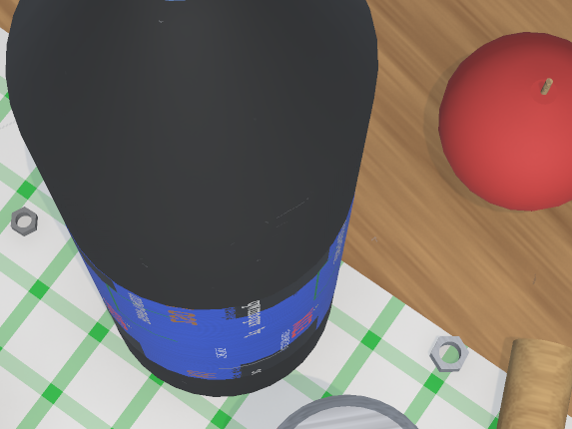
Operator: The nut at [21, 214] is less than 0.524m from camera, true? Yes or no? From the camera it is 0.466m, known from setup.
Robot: Yes
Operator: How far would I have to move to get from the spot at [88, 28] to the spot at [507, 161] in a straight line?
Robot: 0.217m
